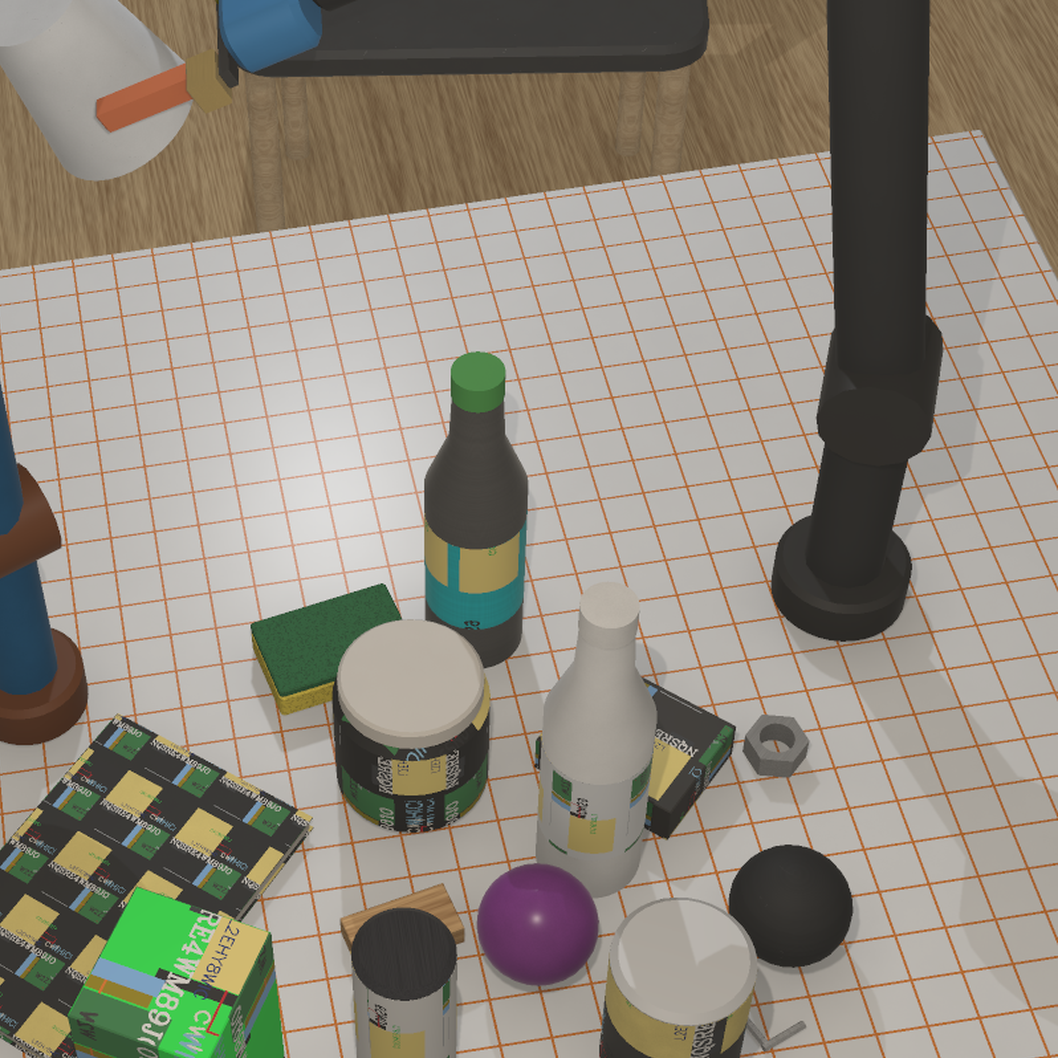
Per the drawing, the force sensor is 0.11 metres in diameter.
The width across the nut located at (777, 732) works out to 0.04 metres.
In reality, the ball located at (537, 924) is 0.06 metres wide.
